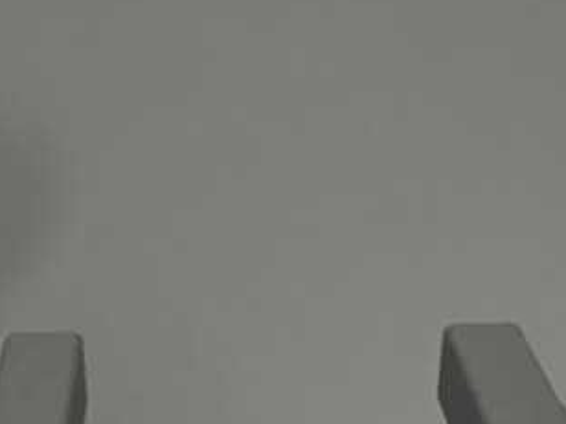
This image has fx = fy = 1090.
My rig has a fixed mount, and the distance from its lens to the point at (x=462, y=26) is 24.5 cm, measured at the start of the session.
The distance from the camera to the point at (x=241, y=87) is 22.8 cm.
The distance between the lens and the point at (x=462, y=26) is 24.5 cm.
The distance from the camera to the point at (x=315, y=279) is 22.3 cm.
